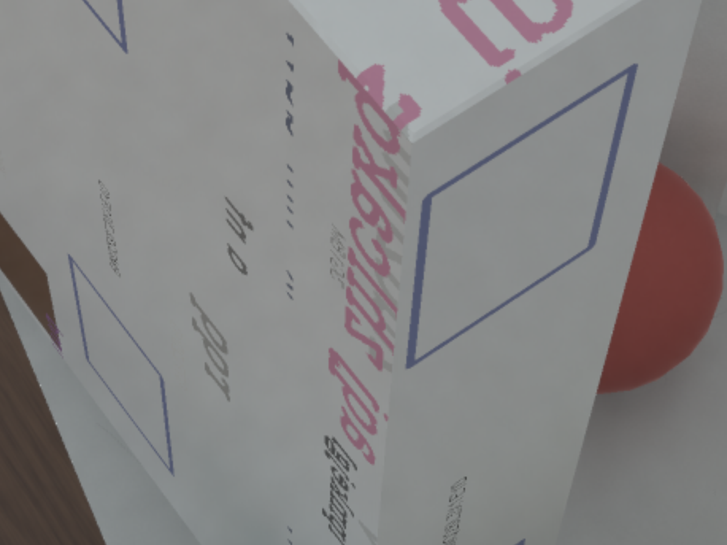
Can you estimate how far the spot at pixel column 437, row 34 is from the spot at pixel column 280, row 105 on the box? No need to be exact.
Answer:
4 centimetres
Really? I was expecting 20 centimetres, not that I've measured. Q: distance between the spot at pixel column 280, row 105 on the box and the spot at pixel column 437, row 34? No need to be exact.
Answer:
4 centimetres
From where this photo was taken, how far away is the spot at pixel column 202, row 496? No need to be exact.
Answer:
56 centimetres
